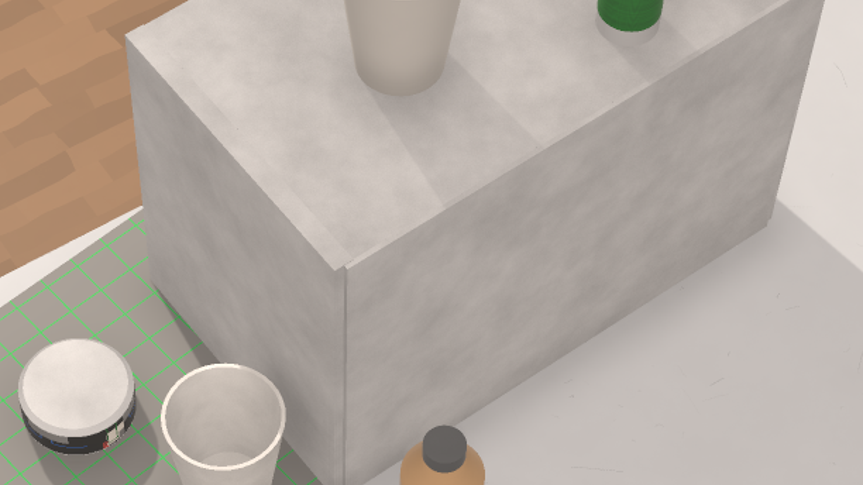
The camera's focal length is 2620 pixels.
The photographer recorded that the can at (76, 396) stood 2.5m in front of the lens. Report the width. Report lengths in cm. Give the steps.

Depth = 250.0 cm (given)
Edge pixels: (19, 396), (134, 396)
Span in pixels = 134 - 19 = 115 px
Actual span = depth * span in pixels / focal length = 250.0 * 115 / 2620 = 11.0 cm
